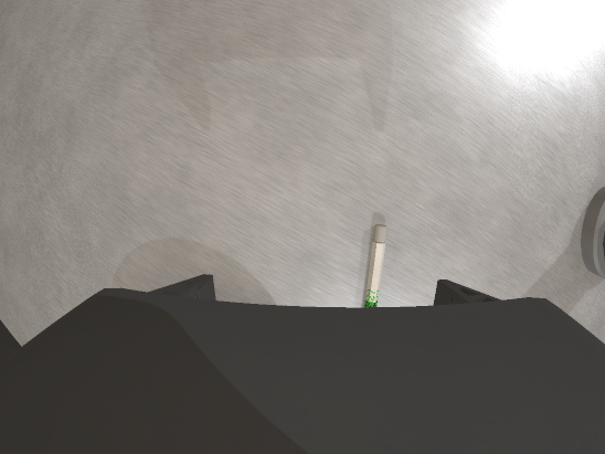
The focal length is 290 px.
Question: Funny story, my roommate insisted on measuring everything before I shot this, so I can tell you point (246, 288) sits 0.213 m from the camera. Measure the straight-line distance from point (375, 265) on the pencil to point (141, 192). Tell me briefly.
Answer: 0.188 m

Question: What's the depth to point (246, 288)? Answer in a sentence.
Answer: It's 0.213 m.

